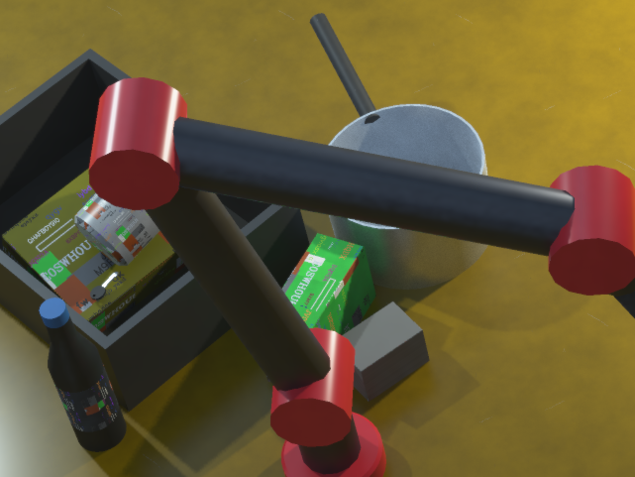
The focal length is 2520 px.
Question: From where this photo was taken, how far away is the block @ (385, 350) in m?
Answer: The depth is 2.89 metres.

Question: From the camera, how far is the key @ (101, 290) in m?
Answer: The key @ (101, 290) sits about 3 metres away.

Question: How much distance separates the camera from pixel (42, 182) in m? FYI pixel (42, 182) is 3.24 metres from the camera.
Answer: It's 3.24 metres, as stated.

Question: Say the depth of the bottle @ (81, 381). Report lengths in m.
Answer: That's 2.84 metres.

